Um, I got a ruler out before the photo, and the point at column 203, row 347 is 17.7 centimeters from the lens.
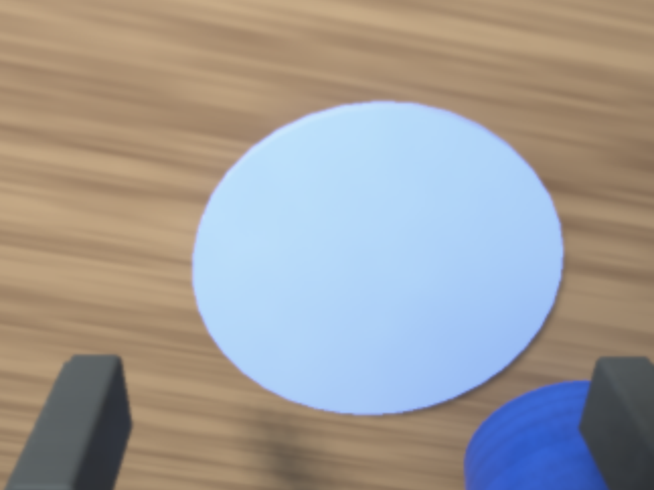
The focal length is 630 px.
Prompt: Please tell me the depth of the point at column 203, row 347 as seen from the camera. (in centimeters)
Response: 17.7 centimeters

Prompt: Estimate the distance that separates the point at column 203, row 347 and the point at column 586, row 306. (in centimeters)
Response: 10.4 centimeters

